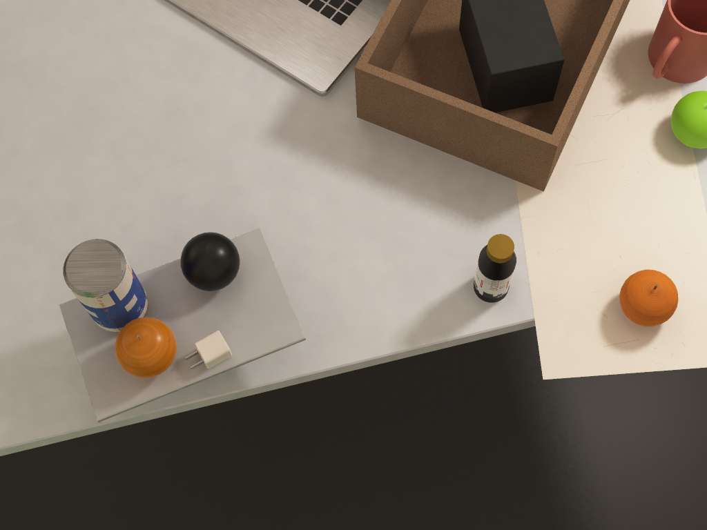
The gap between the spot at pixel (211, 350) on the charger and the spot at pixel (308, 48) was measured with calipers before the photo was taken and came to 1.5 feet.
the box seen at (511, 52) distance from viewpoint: 4.3 feet
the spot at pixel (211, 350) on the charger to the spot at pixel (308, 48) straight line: 1.5 feet
